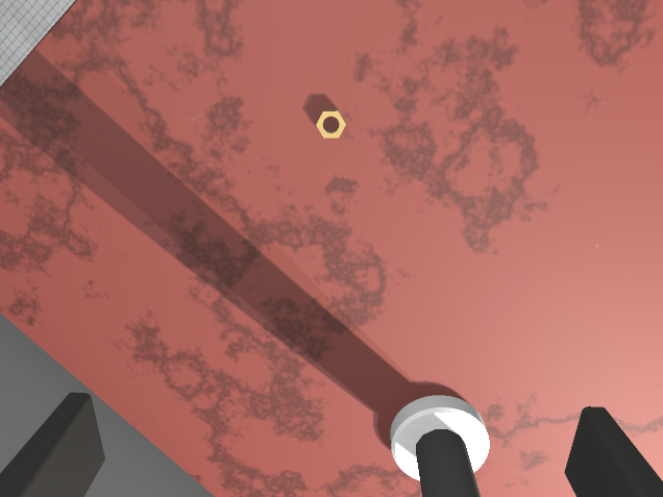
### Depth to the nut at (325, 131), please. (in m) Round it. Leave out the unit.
0.36

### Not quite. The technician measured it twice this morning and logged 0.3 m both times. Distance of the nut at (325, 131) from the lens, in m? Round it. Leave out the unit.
0.3

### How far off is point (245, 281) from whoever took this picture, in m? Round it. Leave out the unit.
0.35

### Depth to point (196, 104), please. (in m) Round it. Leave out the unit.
0.31

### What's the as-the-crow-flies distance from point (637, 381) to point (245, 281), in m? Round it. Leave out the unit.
0.3

